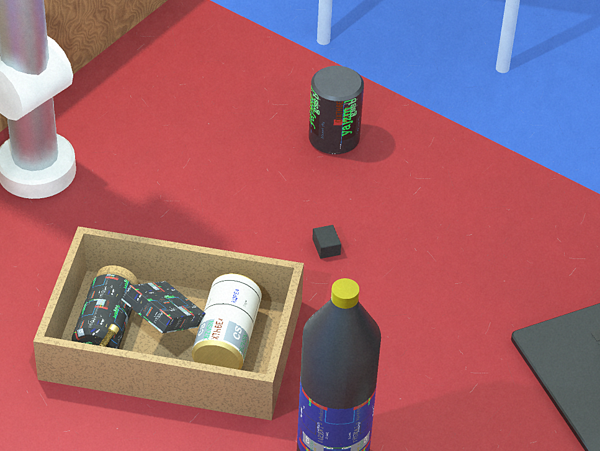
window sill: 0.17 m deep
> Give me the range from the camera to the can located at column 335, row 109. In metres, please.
2.42
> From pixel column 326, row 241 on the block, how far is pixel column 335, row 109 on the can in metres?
0.2
